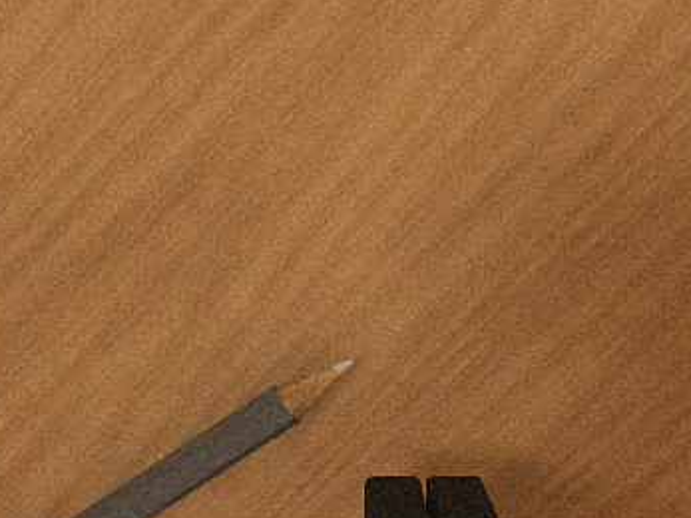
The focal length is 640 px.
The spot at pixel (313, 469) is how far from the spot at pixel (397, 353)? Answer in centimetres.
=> 2.5 centimetres
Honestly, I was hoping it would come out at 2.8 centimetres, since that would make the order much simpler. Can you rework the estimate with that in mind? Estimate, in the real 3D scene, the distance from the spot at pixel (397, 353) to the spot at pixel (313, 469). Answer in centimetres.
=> 2.5 centimetres
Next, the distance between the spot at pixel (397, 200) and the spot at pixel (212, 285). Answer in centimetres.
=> 3.3 centimetres
